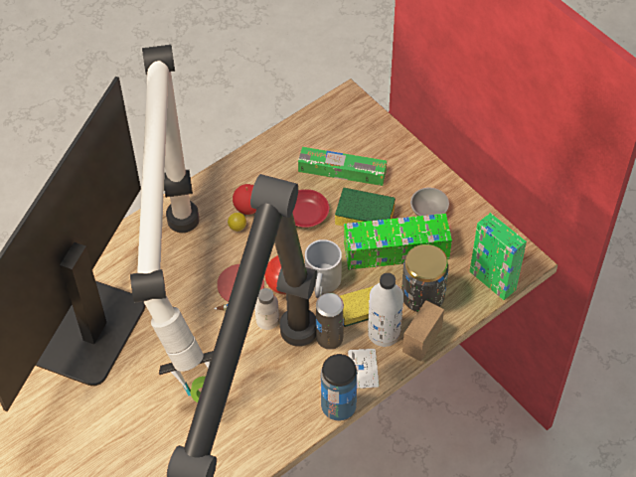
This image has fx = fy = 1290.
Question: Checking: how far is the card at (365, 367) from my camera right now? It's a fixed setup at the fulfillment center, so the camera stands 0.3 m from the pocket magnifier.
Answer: 2.5 m

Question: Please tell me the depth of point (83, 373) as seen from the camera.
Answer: 2.5 m

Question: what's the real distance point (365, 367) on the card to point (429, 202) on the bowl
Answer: 0.4 m

